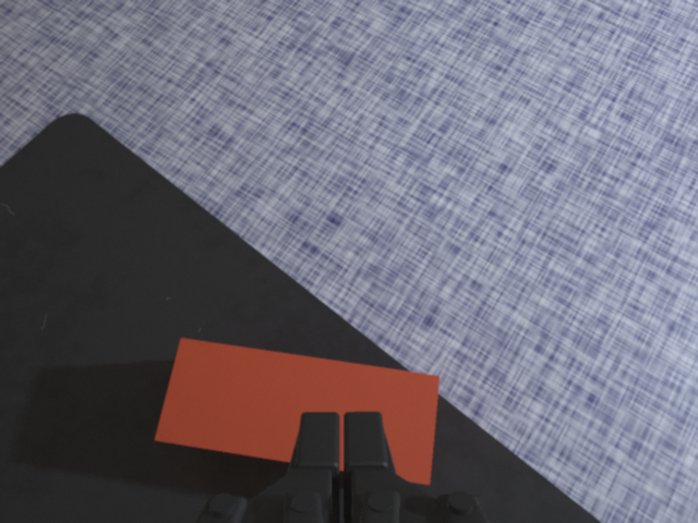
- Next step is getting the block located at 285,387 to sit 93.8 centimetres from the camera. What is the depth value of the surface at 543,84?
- It's roughly 33.7 centimetres from the lens.
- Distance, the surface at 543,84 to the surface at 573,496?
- Just about 24.3 centimetres.
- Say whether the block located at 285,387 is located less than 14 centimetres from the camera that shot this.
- No.
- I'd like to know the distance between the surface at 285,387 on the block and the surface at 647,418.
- Looks like 18.7 centimetres.
